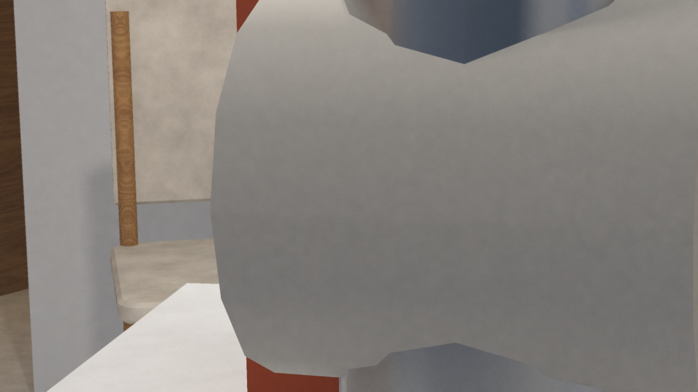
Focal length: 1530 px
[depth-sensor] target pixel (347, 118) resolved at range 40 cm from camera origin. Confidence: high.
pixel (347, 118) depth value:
40 cm
